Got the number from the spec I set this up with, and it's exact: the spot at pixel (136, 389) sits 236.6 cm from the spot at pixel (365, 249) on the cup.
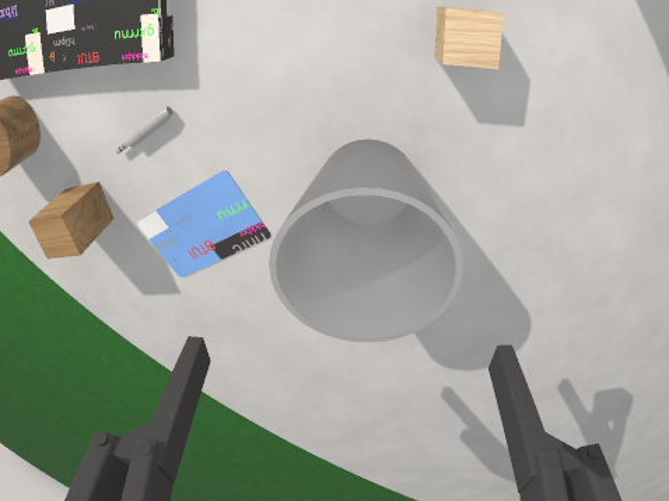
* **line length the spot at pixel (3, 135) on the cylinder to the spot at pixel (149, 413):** 251.6 cm
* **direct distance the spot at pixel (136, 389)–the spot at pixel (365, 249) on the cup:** 236.6 cm
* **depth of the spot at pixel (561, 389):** 44.2 cm
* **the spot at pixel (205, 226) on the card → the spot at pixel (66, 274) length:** 20.4 cm
